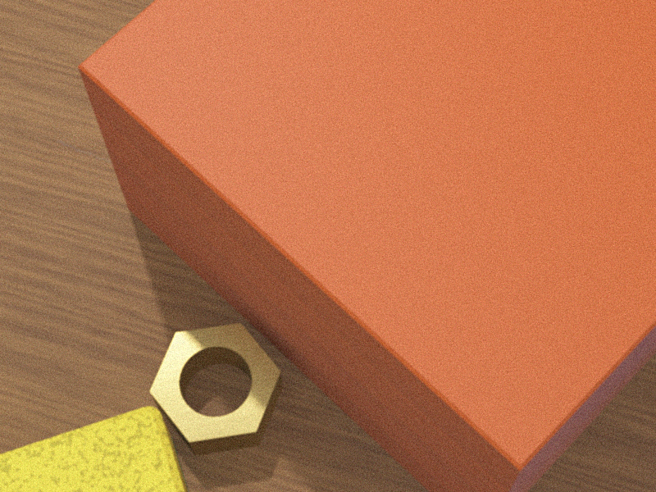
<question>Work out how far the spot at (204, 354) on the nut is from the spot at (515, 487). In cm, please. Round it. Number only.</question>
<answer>11</answer>
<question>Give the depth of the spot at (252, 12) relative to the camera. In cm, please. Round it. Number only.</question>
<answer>35</answer>
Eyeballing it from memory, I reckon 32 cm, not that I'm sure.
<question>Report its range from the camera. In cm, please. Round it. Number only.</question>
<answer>35</answer>
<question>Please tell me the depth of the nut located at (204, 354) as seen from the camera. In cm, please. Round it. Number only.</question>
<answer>40</answer>
